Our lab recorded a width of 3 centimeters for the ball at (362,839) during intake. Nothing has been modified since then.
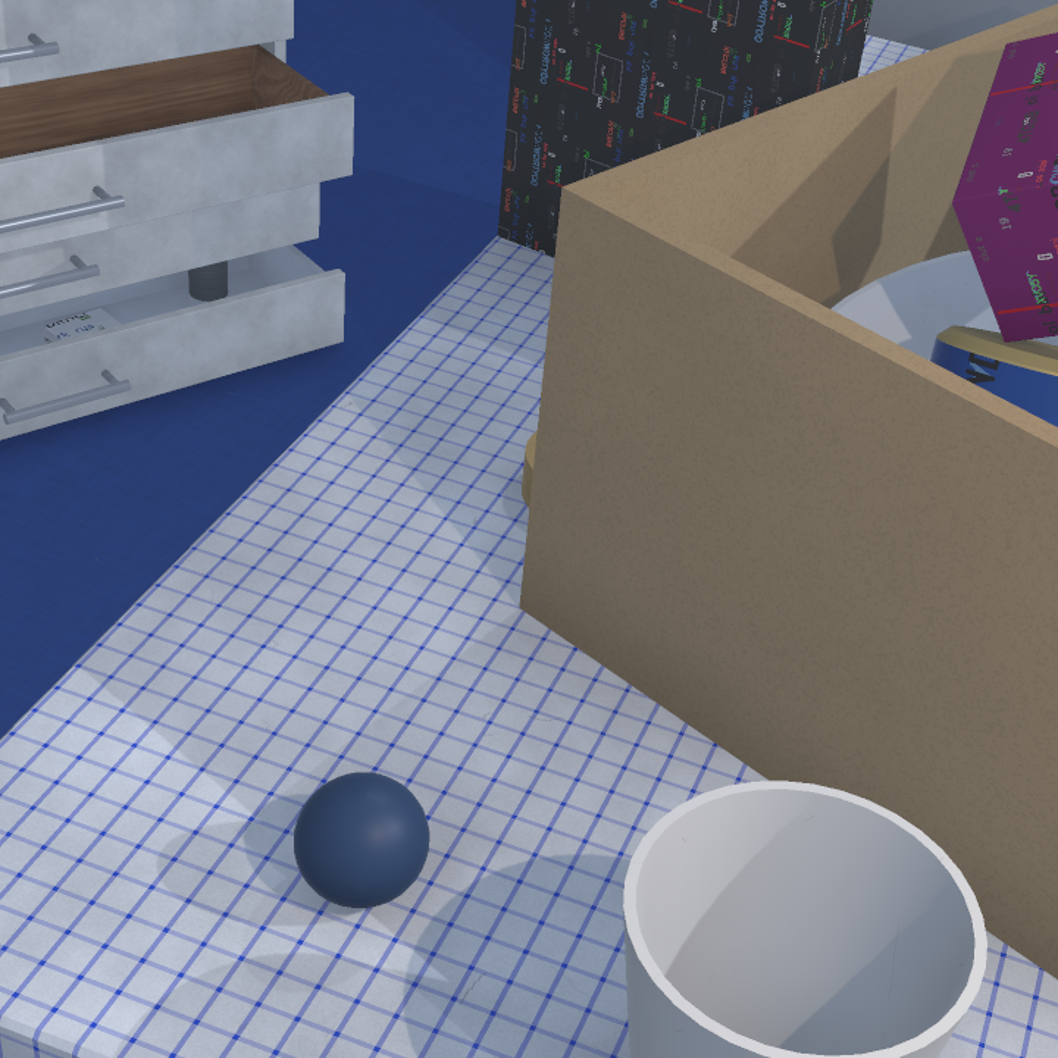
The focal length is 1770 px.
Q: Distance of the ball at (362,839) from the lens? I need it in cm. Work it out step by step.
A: Physical size ≈ 3.0 cm (from the question)
Edges: (294, 839), (428, 839)
Apparent size = 428 − 294 = 134 px
Depth = focal length × physical size ÷ apparent size = 1770 × 3.0 ÷ 134 = 39.6 cm
